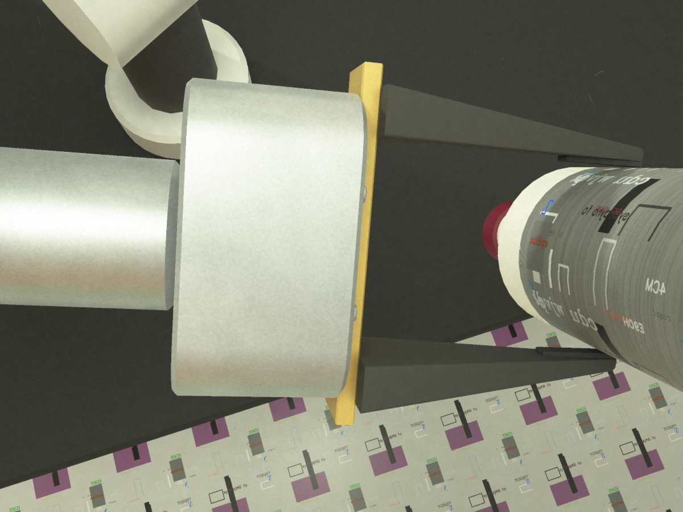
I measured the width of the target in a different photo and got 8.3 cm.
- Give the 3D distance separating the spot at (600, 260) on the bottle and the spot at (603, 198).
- 2.4 cm.
